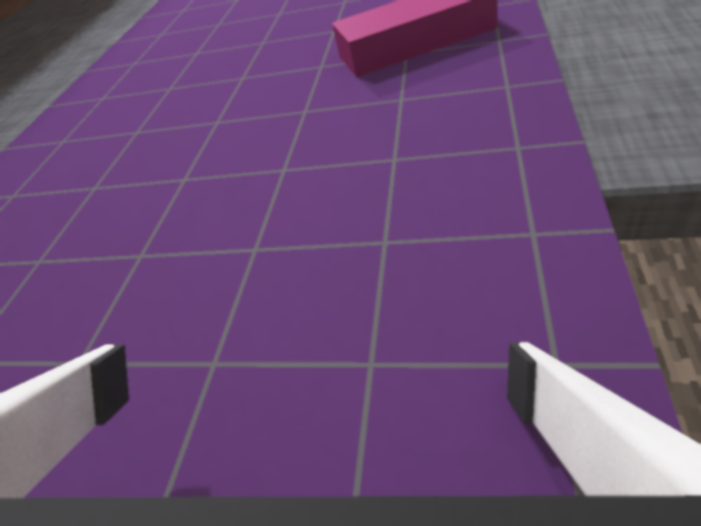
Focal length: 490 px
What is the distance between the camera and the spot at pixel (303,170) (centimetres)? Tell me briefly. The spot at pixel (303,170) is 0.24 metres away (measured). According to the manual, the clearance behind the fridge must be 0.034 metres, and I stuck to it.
The camera is separated from the spot at pixel (303,170) by 24 centimetres.
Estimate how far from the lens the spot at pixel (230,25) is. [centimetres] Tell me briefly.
Measured from the camera, the spot at pixel (230,25) is 41 centimetres away.
